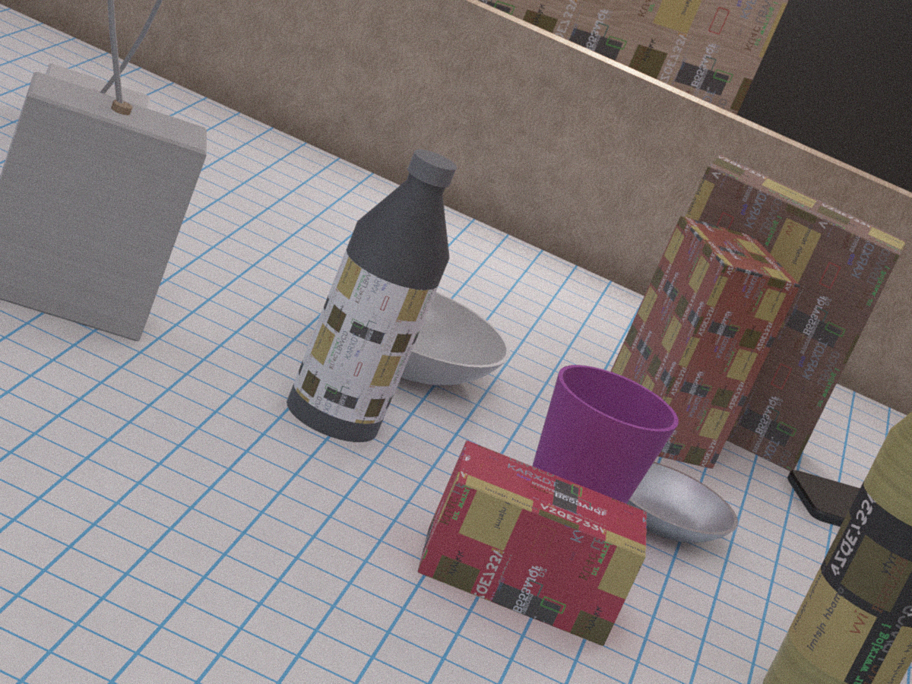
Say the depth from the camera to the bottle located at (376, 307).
1.4 meters
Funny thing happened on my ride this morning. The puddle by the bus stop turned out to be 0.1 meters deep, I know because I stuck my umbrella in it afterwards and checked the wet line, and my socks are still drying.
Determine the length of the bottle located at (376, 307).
0.2 meters
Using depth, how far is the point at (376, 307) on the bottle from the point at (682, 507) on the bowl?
0.3 meters
